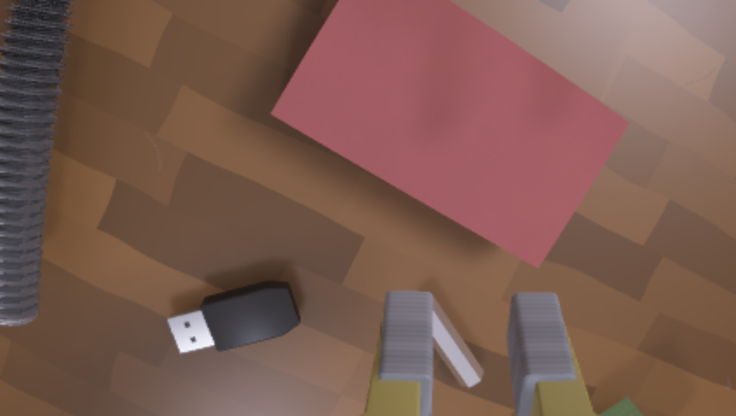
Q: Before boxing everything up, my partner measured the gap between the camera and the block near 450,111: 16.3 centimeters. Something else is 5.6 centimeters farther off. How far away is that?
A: That comes to 21.9 centimeters.
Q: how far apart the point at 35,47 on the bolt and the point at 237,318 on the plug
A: Straight line: 9.5 centimeters.
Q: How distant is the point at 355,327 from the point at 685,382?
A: 12.4 centimeters
